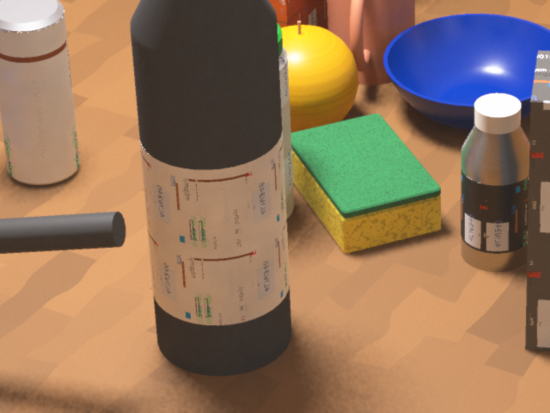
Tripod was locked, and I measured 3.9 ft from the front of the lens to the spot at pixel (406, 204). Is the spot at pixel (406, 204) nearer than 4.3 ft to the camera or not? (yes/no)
yes
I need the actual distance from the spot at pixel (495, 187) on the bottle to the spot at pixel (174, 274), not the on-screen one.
about 0.6 ft
